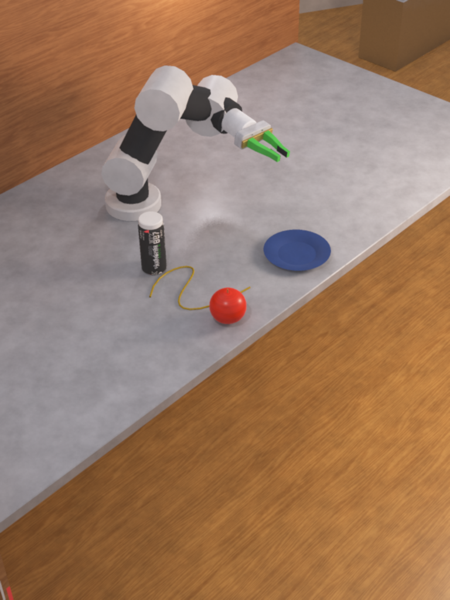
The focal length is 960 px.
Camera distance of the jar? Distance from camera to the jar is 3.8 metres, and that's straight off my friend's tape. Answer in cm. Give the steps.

Depth: about 380.0 cm (as stated)
No estimate is needed, so the answer is 380.0 cm.
